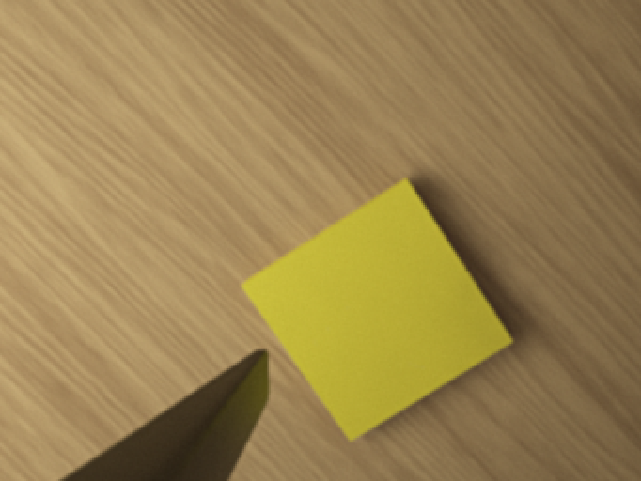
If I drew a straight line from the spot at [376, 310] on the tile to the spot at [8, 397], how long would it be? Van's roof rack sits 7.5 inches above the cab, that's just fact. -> 6.3 inches
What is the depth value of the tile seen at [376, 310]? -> 8.9 inches
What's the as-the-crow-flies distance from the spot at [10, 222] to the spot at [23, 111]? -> 1.8 inches
